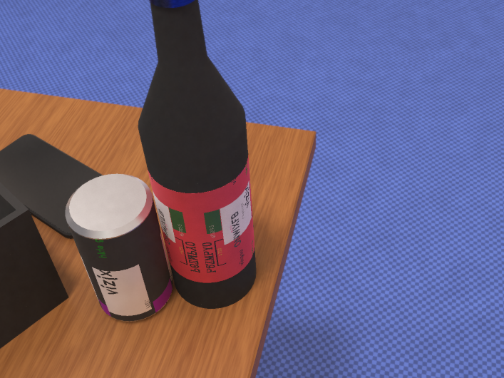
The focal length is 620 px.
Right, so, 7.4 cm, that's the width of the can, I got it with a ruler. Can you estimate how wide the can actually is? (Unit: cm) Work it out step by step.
Actual span = 7.4 cm (given)
So the width is 7.4 cm.
